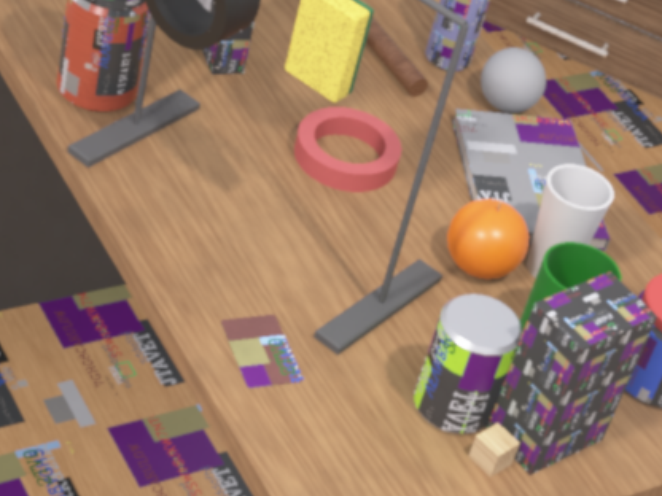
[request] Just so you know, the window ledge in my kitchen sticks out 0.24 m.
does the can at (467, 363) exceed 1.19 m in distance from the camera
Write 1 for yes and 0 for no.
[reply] 1
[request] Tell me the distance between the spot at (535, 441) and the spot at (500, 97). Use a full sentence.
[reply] As the crow flies, the spot at (535, 441) to the spot at (500, 97) is 0.51 m.
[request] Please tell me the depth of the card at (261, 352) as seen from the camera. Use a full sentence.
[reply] Seen from the camera, the card at (261, 352) lies at a depth of 1.63 m.
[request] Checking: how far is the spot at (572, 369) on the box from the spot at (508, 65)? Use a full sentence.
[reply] The Euclidean distance from the spot at (572, 369) on the box to the spot at (508, 65) measures 0.53 m.
